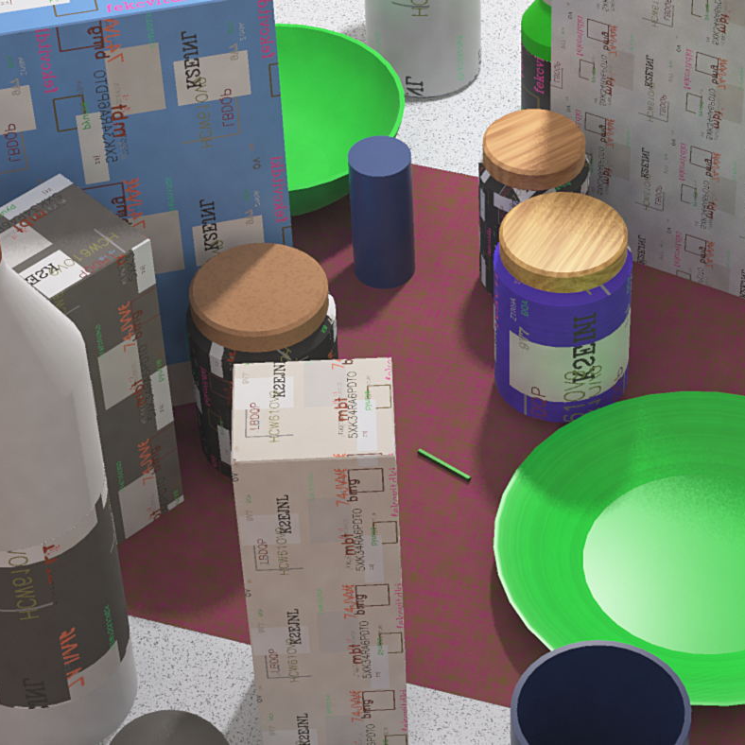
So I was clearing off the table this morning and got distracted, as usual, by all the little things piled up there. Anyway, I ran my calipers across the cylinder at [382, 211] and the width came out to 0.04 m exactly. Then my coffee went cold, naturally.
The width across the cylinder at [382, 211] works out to 0.04 m.
